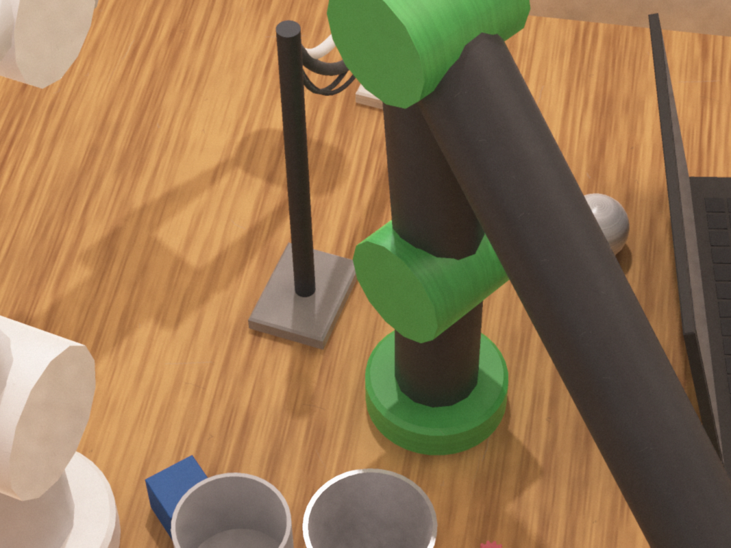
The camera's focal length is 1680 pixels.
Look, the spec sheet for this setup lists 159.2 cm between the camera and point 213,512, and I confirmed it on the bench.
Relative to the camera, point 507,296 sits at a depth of 181 cm.
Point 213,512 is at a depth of 159.2 cm.
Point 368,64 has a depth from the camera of 133.6 cm.
